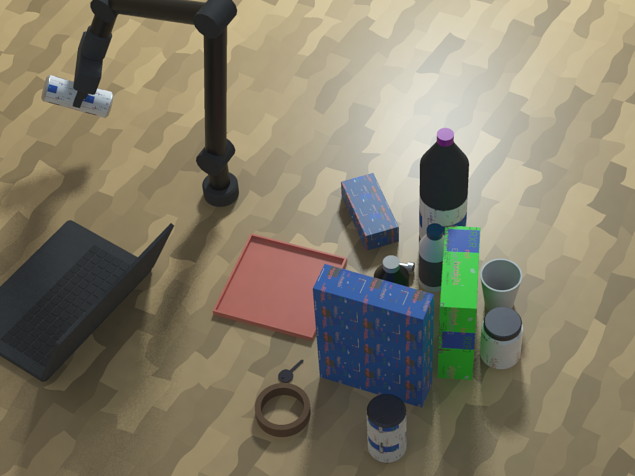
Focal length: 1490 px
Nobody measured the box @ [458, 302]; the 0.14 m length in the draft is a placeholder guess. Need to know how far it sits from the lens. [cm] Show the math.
True size ≈ 27.5 cm
Endpoints: (454, 379), (462, 226)
Size in the image = √((462 - 454)² + (379 - 226)²) = 153 px
Depth = focal length × true size / size in the image = 1490 × 27.5 / 153 = 267.8 cm
